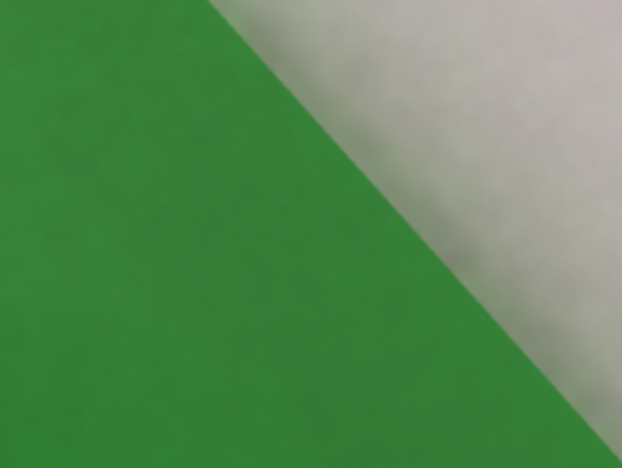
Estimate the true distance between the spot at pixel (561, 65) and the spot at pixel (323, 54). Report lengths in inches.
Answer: It comes to 1.9 inches.
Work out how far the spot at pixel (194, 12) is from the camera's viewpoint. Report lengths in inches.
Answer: The camera is 26.7 inches from the spot at pixel (194, 12).
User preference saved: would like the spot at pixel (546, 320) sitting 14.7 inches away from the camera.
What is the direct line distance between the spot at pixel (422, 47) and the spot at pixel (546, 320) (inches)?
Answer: approx 1.5 inches
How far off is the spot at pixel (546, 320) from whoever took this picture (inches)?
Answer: About 7.8 inches from the camera.
